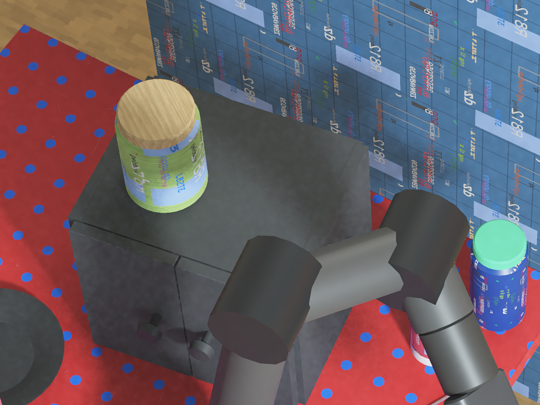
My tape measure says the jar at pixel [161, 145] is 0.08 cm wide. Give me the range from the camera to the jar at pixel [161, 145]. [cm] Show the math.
0.08 cm can't be right, so I'll go by the picture.
Physical size ≈ 8.4 cm
Opposite edges: (119, 152), (202, 138)
Size in pixels = √((202 − 119)² + (152 − 138)²) = 84 px
Focal length ≈ 2550 px
Depth = focal length × physical size / size in pixels = 2550 × 8.4 / 84 = 255.0 cm
